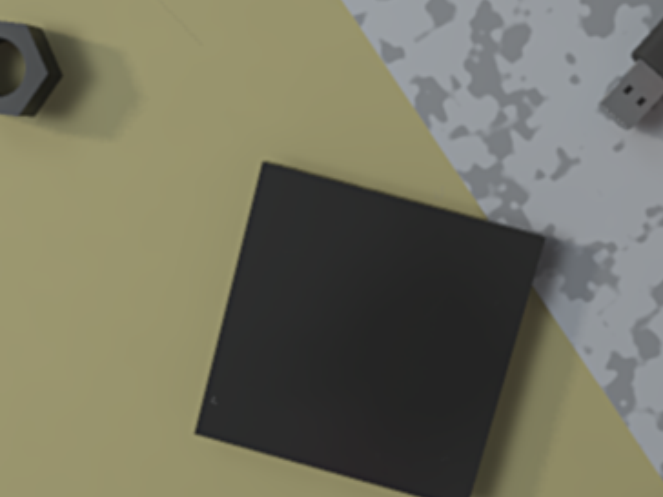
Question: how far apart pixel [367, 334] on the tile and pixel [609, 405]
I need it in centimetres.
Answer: 5.5 cm.

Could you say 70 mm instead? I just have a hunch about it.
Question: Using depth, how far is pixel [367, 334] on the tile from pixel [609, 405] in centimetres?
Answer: 5.5 cm.

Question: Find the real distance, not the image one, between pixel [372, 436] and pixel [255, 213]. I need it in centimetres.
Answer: 5.3 cm.

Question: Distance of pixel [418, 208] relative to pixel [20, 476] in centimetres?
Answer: 10.9 cm.

